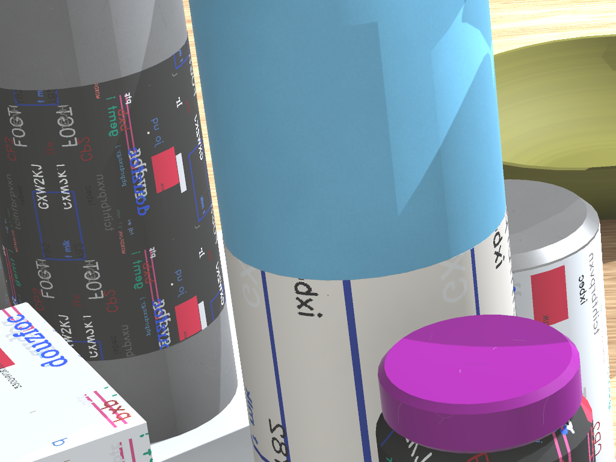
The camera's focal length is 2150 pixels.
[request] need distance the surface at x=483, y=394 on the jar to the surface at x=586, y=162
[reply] around 20.4 inches
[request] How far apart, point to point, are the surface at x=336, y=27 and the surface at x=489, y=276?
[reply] around 3.9 inches
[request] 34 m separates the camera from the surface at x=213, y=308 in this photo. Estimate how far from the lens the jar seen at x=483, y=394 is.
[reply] around 22.3 inches
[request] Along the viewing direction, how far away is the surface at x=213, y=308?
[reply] Roughly 34.2 inches. The 34 m figure must have the wrong number or unit.
